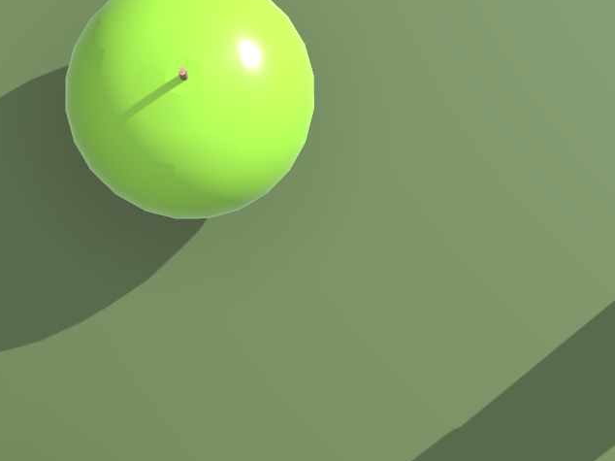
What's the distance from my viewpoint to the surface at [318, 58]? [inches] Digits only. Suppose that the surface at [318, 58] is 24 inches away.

24

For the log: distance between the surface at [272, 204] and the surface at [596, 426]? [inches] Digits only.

7

